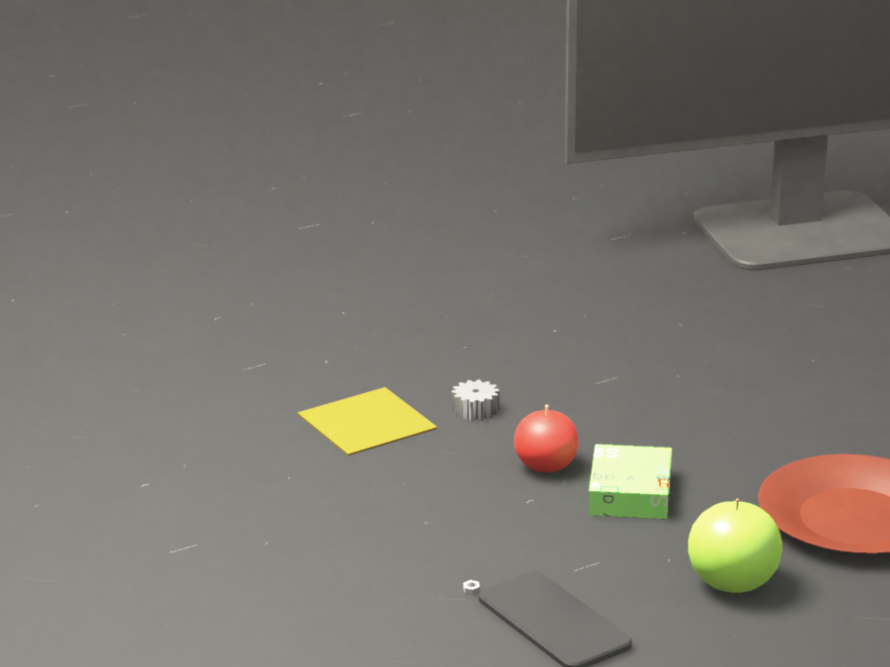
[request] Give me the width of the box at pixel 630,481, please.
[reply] 0.07m.
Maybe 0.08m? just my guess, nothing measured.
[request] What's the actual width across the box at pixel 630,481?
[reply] 0.07m.
